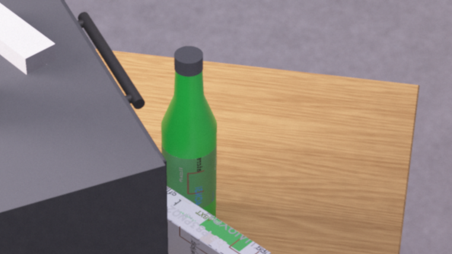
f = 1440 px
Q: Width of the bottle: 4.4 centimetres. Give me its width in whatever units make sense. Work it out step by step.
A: True size: about 4.4 cm (given)
So the width is 4.4 cm.
